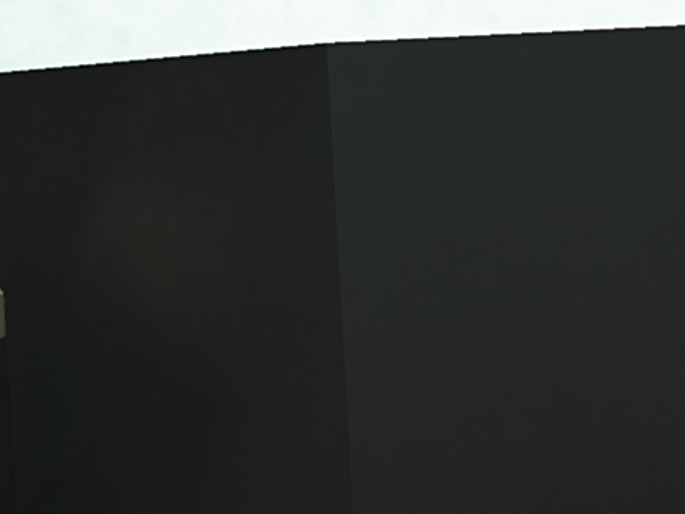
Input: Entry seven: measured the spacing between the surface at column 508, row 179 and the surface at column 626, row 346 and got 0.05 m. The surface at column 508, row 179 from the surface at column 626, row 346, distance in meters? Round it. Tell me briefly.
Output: 0.05 m, going by the figure you gave.
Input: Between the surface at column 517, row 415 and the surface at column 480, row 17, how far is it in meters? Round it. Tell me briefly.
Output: Straight line: 2.97 m.
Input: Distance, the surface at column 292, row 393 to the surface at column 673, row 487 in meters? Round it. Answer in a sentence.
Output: I get 0.09 m.
